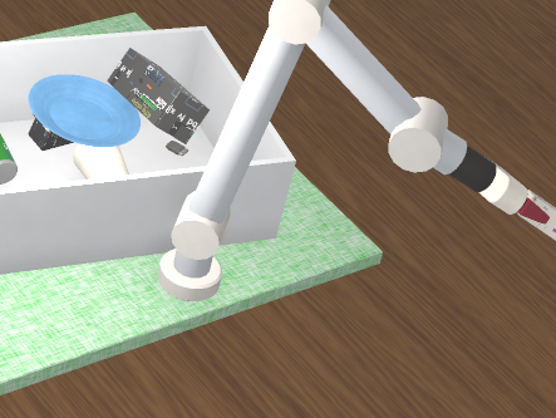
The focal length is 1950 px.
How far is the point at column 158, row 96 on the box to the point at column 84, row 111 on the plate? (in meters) The 3D distance between the point at column 158, row 96 on the box and the point at column 84, row 111 on the plate comes to 0.15 metres.
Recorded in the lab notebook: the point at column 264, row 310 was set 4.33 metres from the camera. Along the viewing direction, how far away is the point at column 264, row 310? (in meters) The point at column 264, row 310 sits 4.33 metres from the camera.
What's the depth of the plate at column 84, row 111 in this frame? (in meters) The distance between the lens and the plate at column 84, row 111 is 3.15 metres.
